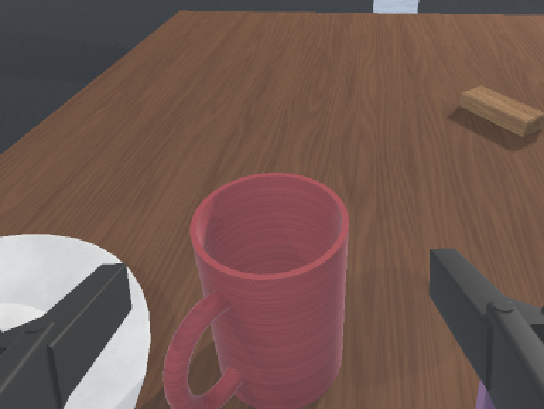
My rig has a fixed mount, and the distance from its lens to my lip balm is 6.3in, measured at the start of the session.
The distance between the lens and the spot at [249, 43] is 27.3in.
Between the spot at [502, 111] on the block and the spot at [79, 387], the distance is 17.2in.
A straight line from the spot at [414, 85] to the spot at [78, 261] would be 16.9in long.
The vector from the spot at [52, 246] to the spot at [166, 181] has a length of 4.5in.
